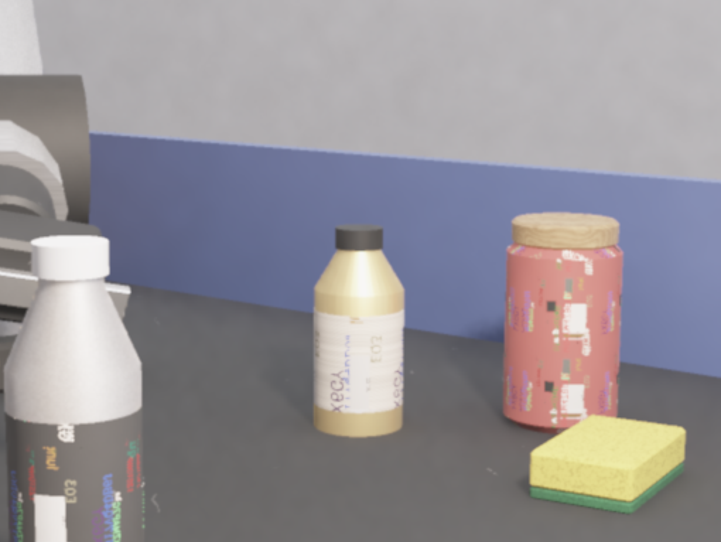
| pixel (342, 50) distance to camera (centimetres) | 394.8 |
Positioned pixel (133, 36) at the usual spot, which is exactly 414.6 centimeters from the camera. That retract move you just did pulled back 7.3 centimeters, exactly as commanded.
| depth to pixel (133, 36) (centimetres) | 414.6 |
